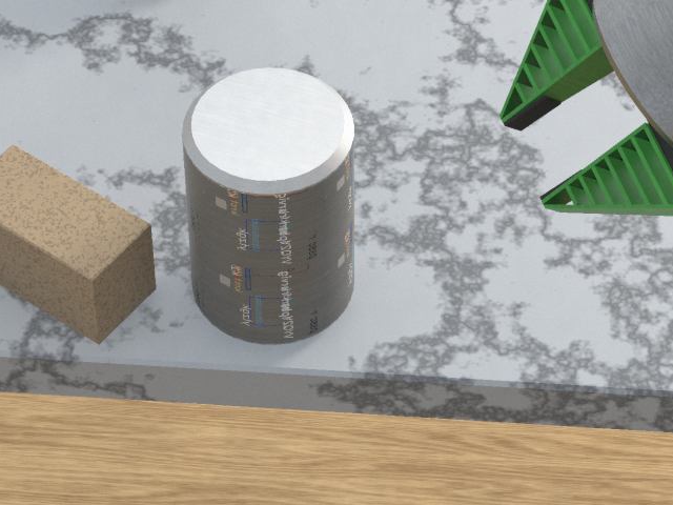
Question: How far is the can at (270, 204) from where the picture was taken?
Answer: 1.26 metres

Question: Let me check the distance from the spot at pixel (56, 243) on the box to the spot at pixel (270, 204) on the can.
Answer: 0.11 metres

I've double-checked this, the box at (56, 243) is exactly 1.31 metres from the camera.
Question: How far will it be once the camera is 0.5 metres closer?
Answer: 0.81 metres

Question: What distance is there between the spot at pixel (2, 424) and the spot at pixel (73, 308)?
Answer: 1.13 metres

